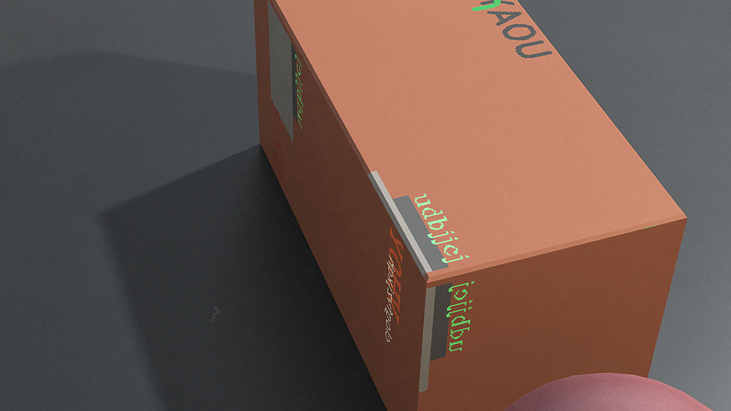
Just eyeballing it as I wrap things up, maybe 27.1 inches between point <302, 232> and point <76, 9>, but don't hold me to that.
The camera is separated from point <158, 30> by 18.3 inches.
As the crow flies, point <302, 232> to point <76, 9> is 5.5 inches.
